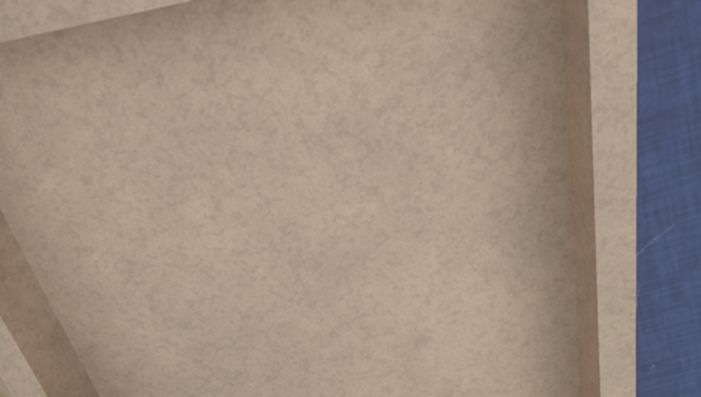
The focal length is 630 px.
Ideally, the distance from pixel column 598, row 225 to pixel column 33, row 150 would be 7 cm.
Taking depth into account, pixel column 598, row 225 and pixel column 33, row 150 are 11.8 cm apart.
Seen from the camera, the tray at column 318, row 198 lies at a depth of 13.9 cm.
